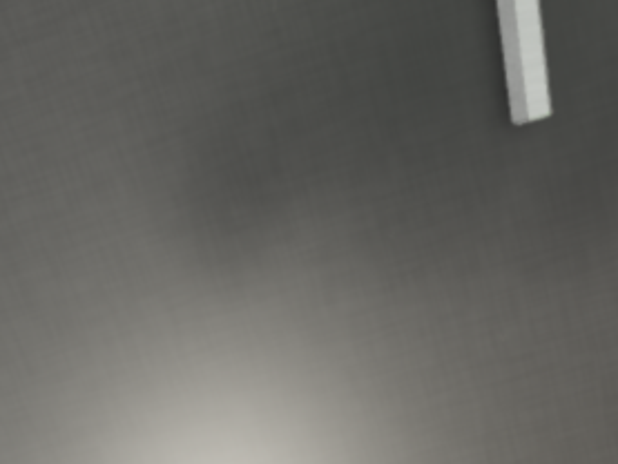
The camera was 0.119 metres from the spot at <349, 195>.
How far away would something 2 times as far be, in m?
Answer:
0.238 metres.
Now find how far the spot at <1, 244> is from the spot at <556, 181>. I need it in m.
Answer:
0.111 metres.
